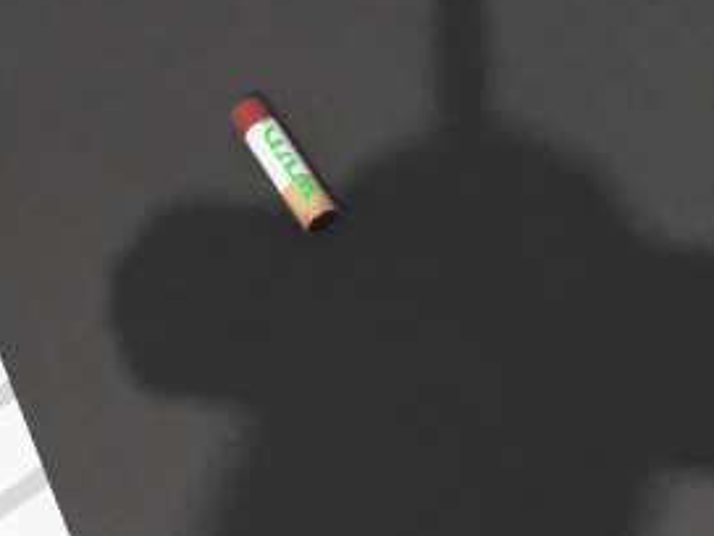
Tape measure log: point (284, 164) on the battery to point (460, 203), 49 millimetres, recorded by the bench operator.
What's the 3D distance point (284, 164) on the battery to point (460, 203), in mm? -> 49 mm
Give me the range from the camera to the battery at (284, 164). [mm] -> 279 mm
